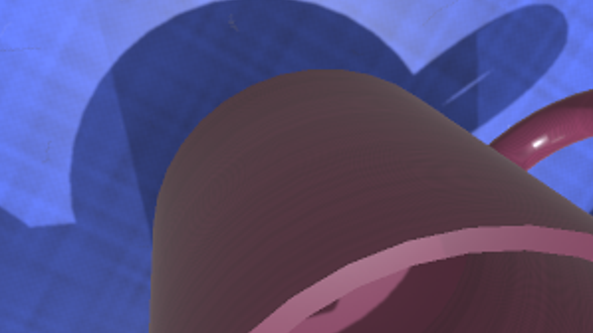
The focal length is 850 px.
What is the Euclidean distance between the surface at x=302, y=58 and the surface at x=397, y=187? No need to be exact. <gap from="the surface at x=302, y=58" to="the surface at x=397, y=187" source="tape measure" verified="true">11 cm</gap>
11 cm

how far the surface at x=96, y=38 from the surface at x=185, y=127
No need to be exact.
3 cm

